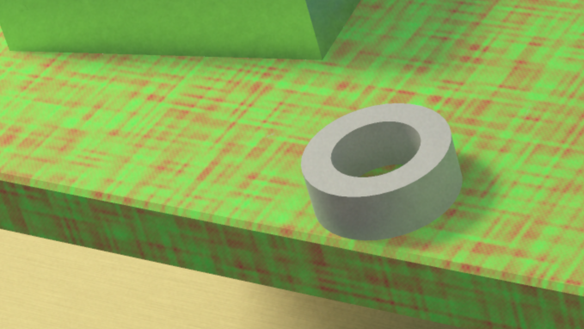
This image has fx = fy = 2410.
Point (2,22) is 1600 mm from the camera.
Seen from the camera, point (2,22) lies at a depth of 1600 mm.
